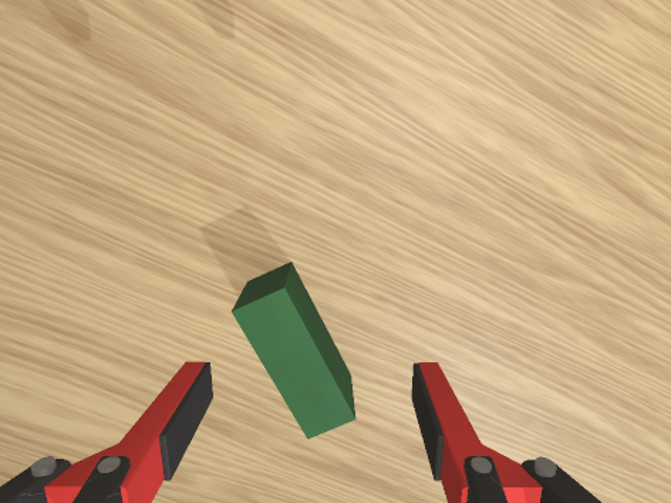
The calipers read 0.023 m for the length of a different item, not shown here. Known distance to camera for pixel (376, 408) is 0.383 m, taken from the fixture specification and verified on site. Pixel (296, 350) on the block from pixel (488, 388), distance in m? 0.204 m.
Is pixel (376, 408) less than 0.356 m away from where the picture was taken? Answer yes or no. No.
